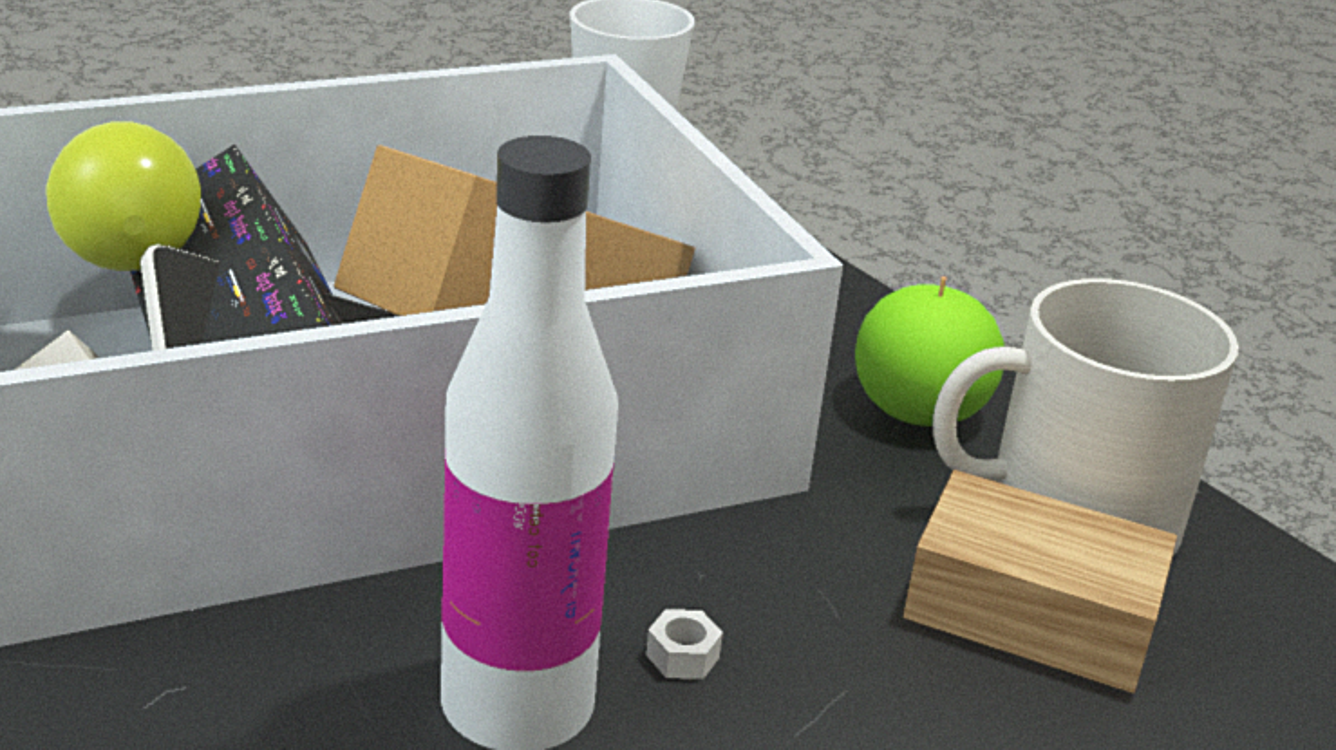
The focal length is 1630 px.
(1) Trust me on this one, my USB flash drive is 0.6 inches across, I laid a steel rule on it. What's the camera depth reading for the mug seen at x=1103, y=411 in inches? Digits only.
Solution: 27
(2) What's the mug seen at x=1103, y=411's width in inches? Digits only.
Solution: 4
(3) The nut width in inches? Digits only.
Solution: 1.1
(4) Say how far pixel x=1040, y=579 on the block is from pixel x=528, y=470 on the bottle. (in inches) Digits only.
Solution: 9.3
